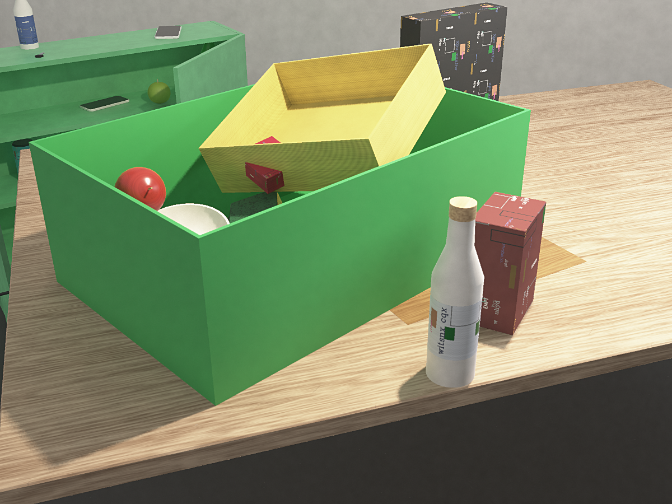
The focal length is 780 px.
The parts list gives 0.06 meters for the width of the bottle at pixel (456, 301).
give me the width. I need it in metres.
0.06 meters

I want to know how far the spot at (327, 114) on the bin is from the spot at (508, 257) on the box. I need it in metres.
0.44 meters

